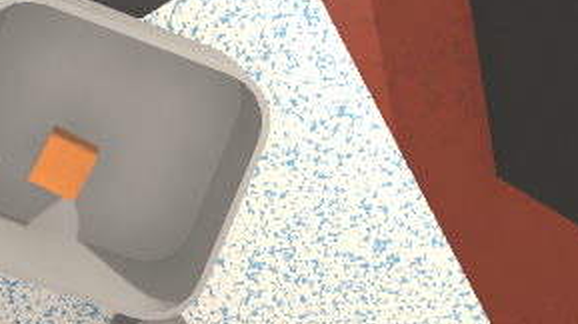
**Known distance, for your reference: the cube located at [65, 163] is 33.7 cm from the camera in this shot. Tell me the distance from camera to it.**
33.7 cm.

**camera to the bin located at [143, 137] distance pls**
36.3 cm.

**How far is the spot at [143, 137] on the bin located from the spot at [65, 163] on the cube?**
4.2 cm.

